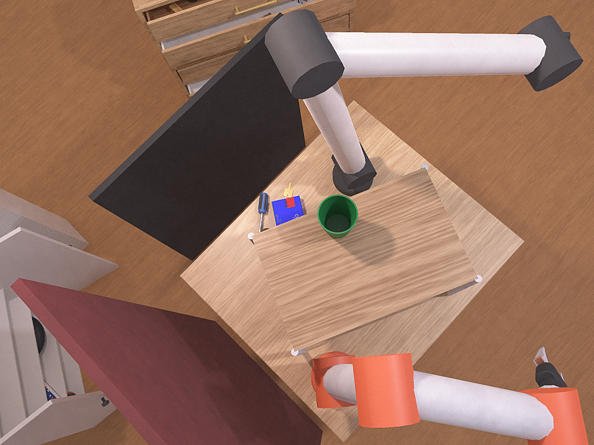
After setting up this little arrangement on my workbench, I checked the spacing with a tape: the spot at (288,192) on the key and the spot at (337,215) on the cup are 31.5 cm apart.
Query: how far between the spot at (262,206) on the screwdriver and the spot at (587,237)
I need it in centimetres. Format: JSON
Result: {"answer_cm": 136.2}
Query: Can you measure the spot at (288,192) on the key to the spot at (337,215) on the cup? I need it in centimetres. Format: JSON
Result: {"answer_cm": 31.5}
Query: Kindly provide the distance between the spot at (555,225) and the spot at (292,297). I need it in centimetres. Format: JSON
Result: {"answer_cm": 140.9}
